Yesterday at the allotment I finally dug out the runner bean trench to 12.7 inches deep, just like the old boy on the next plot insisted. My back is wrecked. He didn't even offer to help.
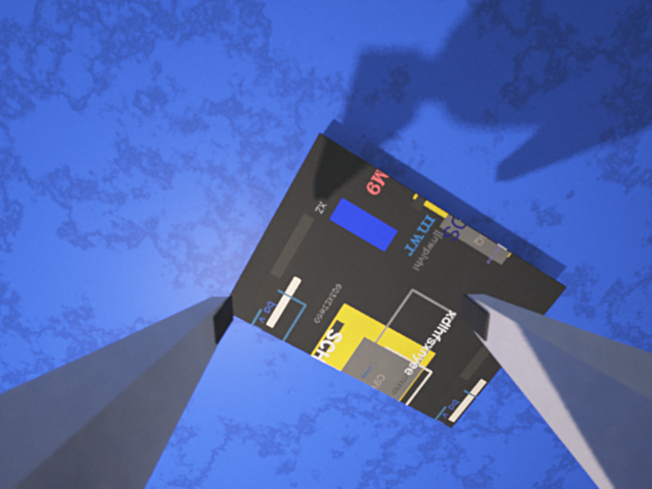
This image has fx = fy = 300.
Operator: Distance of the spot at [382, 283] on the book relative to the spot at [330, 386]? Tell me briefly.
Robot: Roughly 4.6 inches in a straight line.
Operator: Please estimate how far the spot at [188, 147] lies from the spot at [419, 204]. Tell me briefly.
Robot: Around 6.8 inches, point to point.
